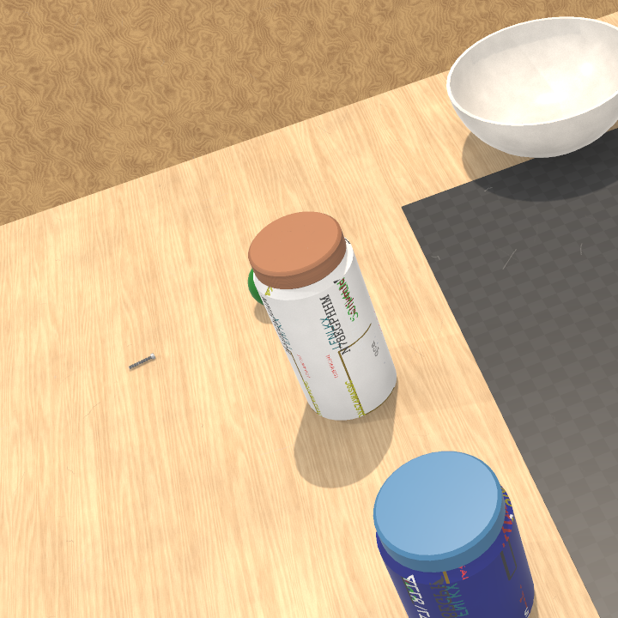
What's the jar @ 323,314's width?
roughly 6.5 cm
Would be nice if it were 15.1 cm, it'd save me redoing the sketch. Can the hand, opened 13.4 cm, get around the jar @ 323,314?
Yes
